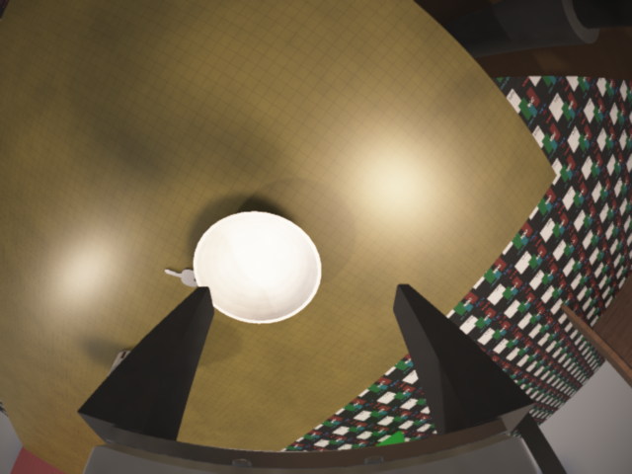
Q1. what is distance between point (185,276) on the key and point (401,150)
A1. about 251 mm

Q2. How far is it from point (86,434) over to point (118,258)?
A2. about 612 mm

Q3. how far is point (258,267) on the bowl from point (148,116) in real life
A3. about 182 mm

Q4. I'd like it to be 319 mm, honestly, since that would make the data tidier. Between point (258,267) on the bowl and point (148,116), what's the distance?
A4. about 182 mm

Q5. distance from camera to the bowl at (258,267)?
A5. about 288 mm

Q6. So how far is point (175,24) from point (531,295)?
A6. about 1904 mm

